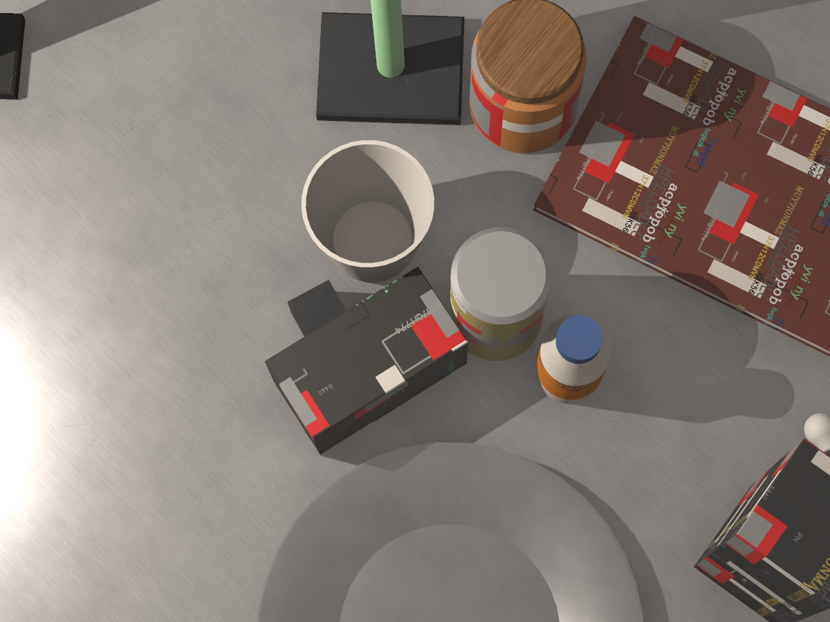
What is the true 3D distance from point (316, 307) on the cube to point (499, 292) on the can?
0.15 m
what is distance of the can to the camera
1.2 m
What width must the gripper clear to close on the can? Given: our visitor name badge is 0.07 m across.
0.06 m
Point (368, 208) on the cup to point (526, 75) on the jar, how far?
0.17 m
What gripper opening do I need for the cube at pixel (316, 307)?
0.03 m
